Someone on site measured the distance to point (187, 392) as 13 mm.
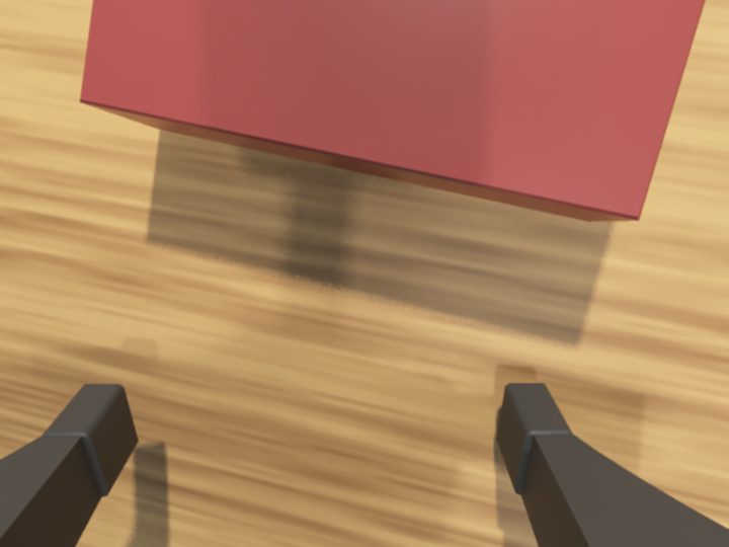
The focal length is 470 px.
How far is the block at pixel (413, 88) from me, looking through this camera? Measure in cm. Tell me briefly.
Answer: It's 8 centimeters away.
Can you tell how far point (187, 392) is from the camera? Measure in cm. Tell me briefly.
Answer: 13 mm can't be right. It looks like about 13 centimeters.
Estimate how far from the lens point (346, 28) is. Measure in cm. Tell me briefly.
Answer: The depth is 8 centimeters.
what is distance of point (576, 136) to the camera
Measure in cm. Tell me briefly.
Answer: Point (576, 136) sits about 8 centimeters away.
